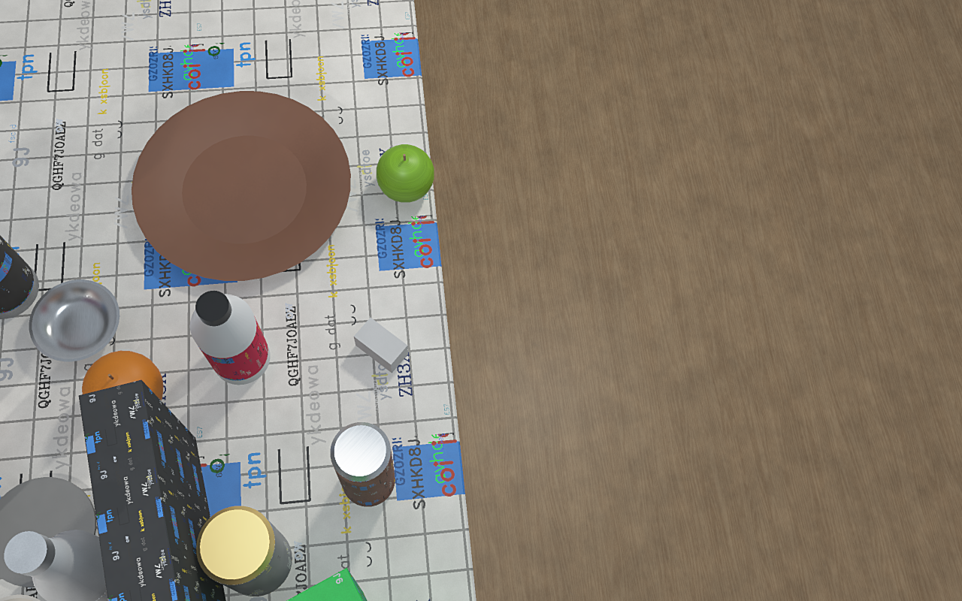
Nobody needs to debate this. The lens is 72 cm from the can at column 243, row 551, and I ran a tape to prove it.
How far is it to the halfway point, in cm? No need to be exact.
36
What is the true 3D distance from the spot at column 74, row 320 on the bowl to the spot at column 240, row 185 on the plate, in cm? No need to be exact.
20
